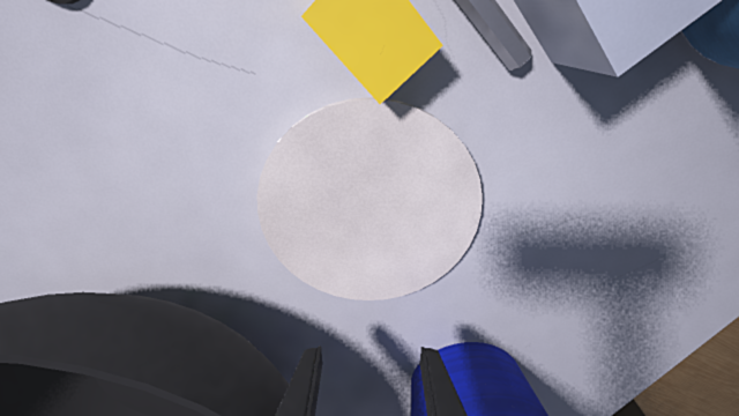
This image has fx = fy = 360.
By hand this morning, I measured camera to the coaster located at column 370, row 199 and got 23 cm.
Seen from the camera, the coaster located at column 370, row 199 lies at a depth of 23 cm.
